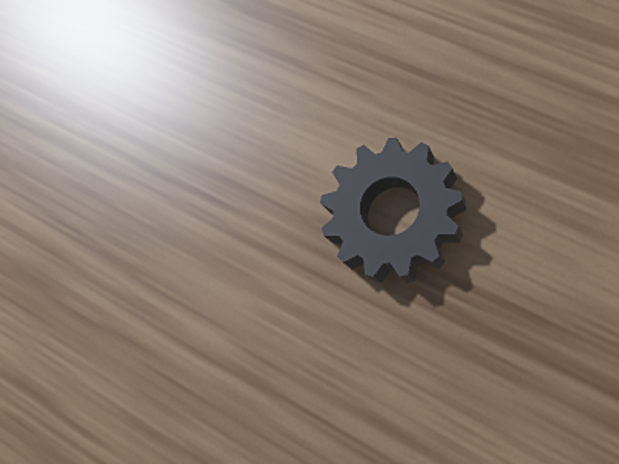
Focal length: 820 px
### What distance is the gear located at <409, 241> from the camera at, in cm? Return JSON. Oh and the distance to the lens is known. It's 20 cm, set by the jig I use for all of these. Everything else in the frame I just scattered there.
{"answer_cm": 20}

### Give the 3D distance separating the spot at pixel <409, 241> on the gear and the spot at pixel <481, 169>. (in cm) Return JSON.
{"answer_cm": 2.8}

